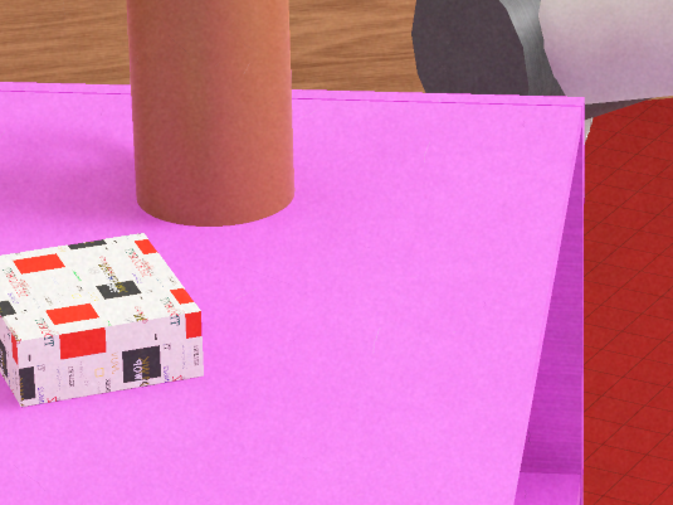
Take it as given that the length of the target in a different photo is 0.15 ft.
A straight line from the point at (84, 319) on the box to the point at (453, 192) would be 0.8 ft long.
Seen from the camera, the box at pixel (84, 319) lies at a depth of 5 ft.
